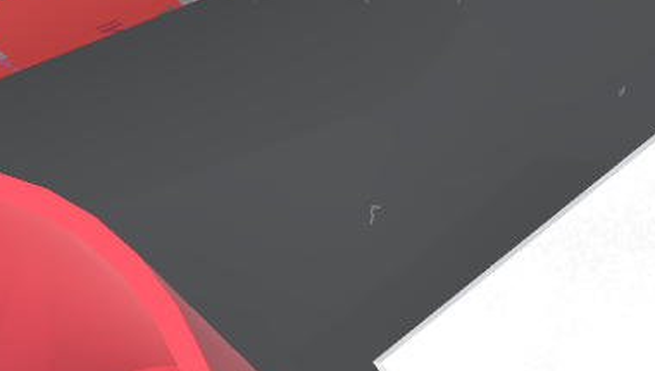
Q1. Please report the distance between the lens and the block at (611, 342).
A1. 16.5 centimeters

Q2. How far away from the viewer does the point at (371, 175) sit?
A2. 21.6 centimeters

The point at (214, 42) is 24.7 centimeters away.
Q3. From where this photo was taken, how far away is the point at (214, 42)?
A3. 24.7 centimeters

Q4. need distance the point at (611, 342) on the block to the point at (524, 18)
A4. 8.3 centimeters

